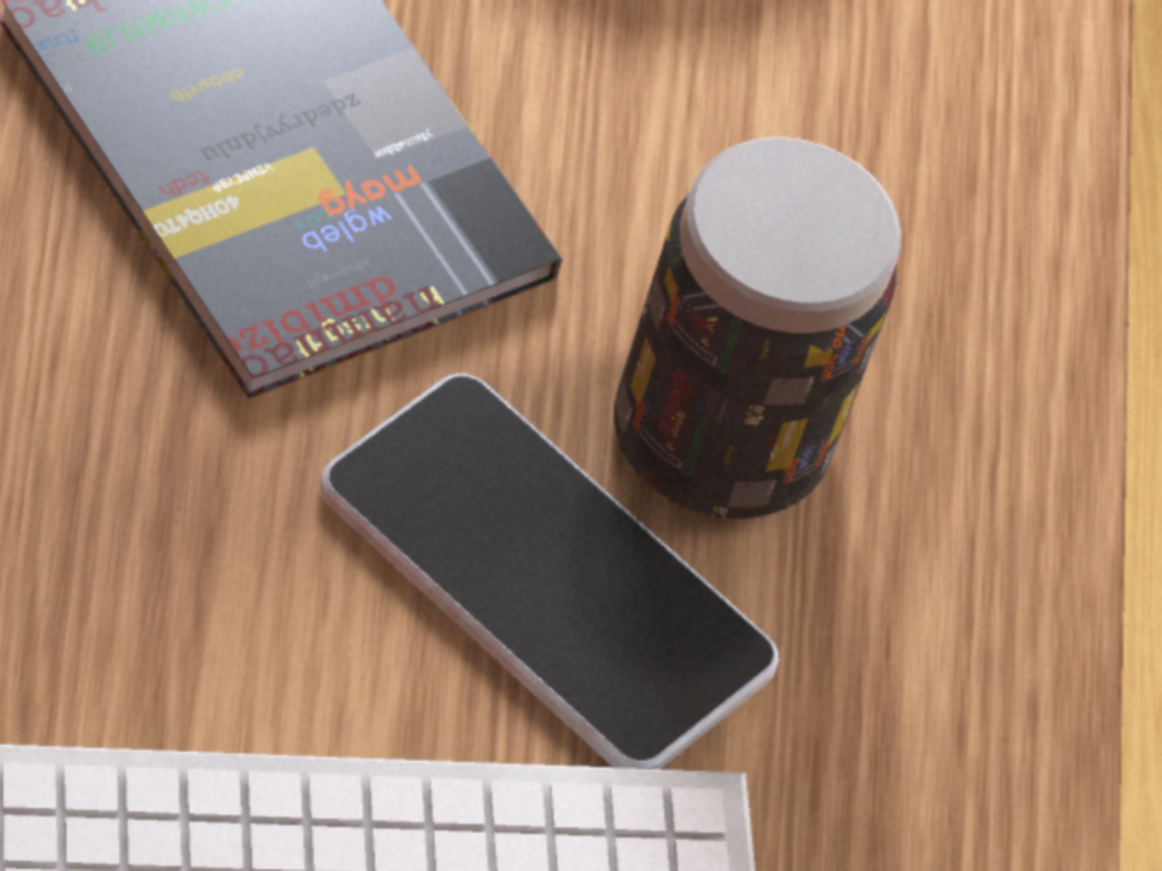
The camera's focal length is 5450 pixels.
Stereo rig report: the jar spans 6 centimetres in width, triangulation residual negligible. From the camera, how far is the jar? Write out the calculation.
Actual span = 6.0 cm (your figure)
Edge pixels: (648, 291), (866, 364)
Span in the image = sqrt((866 - 648)^2 + (364 - 291)^2) = 230 px
Distance = focal length * actual span / span in the image = 5450 * 6.0 / 230 = 142.2 cm
